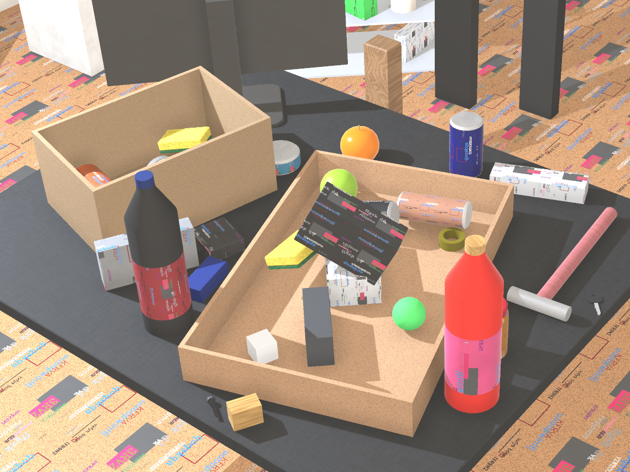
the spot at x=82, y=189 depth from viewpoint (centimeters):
229
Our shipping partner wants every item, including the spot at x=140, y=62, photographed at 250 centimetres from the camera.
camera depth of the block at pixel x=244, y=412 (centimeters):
197
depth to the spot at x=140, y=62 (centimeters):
266
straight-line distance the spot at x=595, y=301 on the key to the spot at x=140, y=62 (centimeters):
109
